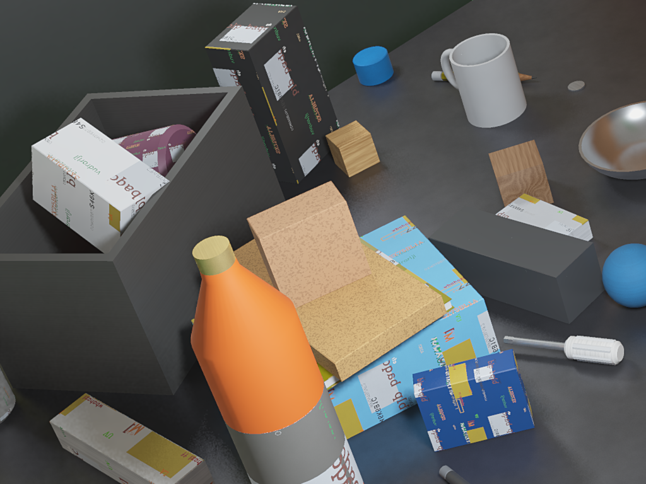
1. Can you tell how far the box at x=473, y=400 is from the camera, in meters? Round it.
Approximately 1.6 m.
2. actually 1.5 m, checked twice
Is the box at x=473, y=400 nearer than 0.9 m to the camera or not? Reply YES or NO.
NO.
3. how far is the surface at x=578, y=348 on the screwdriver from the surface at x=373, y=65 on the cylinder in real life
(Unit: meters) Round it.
Approximately 0.6 m.
